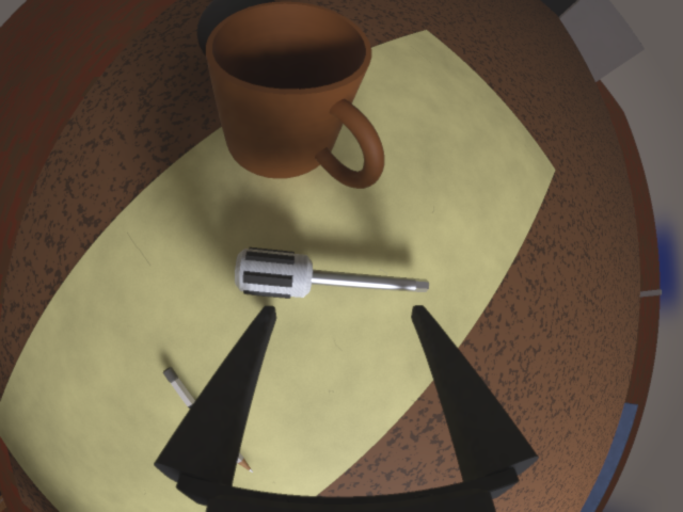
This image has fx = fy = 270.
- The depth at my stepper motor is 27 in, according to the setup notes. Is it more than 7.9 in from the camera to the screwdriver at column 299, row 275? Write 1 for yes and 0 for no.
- 0
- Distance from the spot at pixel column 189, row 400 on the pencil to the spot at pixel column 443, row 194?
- 8.8 in
